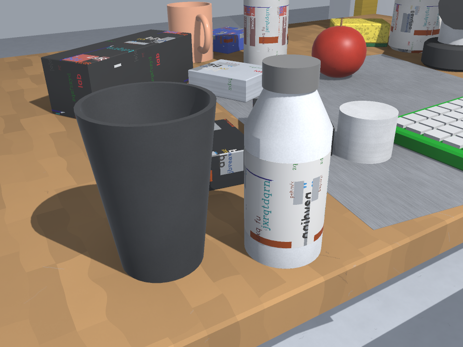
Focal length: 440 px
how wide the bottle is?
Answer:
The bottle: about 4.7cm.
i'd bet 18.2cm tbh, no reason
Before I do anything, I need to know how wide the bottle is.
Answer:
Around 4.7cm, I'd say.
